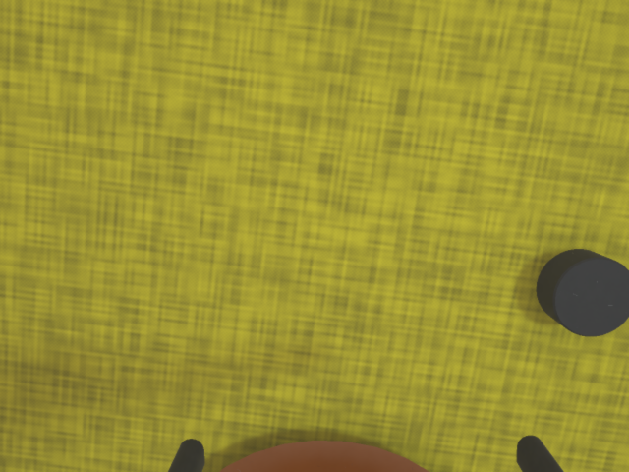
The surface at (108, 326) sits 10 inches from the camera.
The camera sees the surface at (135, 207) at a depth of 10 inches.
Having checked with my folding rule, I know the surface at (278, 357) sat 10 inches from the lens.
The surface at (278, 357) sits 10 inches from the camera.
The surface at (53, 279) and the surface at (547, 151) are 10 inches apart.
